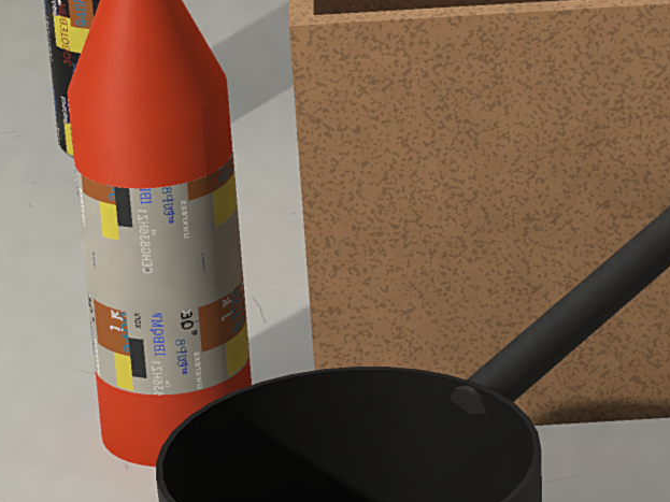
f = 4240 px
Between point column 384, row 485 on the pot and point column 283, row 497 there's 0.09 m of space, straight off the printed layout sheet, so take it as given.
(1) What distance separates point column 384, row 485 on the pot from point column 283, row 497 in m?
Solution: 0.09 m
